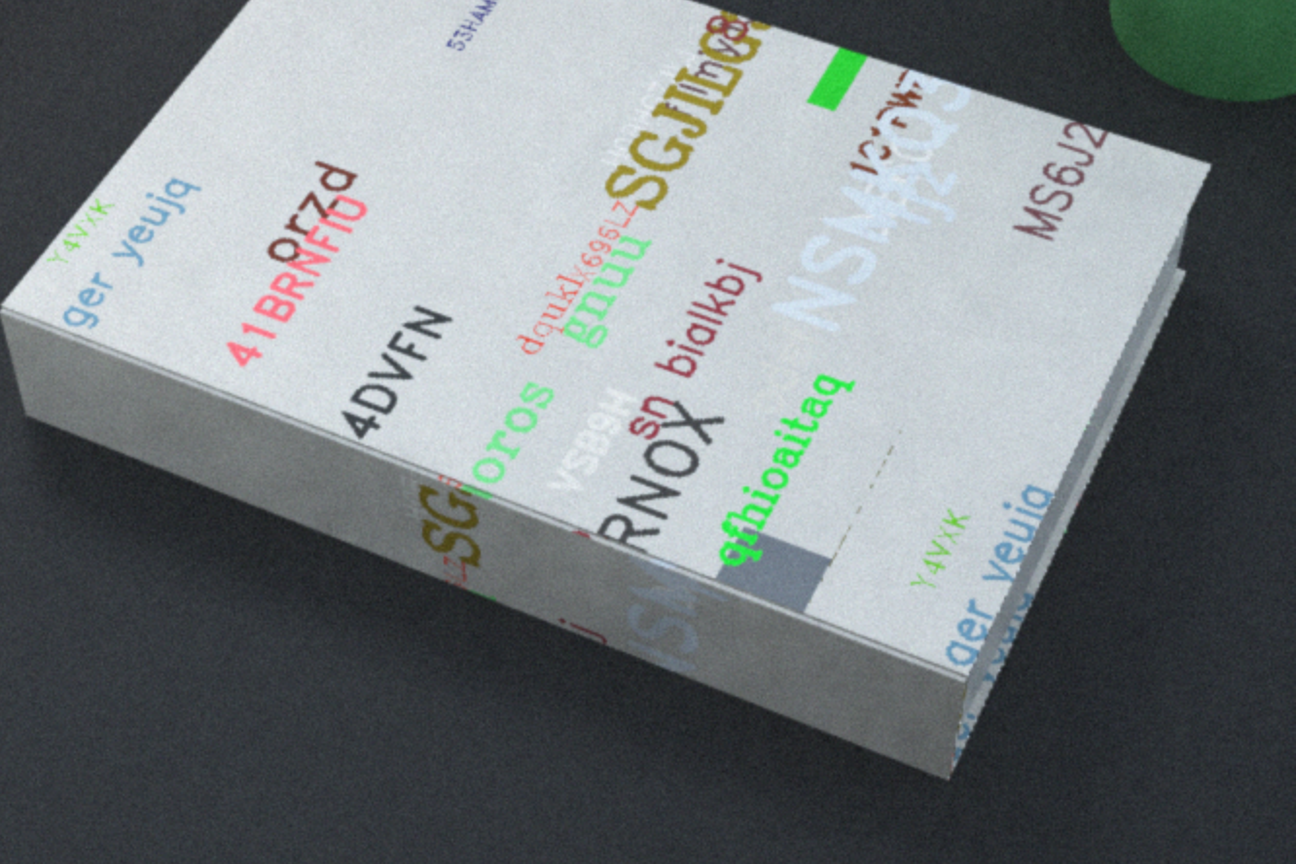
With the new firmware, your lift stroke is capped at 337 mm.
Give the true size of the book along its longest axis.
roughly 213 mm
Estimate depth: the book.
roughly 566 mm
